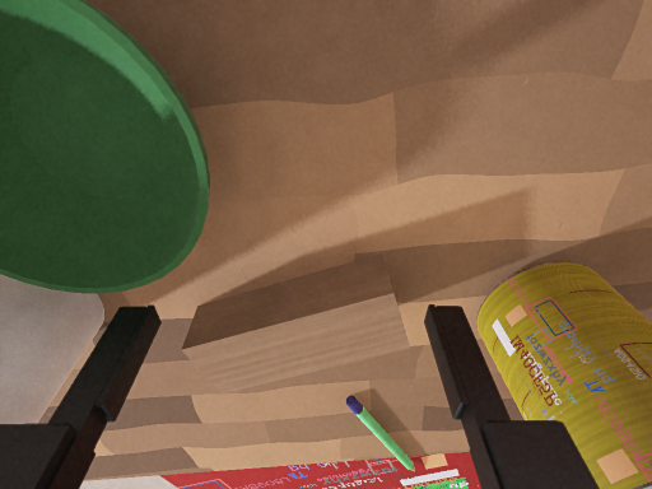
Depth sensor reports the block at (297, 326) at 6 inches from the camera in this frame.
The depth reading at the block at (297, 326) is 6 inches.
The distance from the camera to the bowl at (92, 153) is 5 inches.
